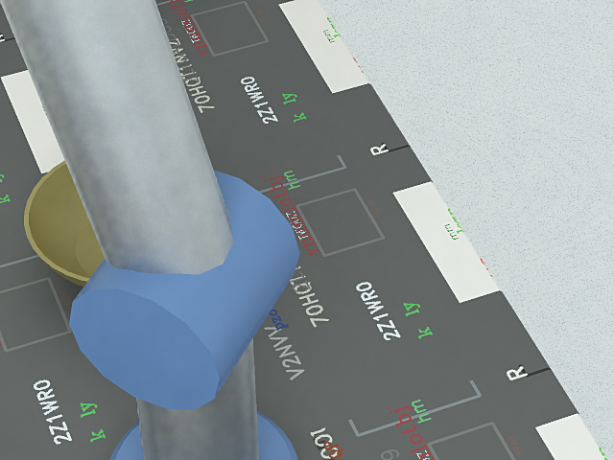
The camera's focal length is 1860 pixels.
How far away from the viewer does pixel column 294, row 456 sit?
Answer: about 104.7 centimeters
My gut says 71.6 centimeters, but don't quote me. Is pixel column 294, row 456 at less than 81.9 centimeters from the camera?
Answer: no
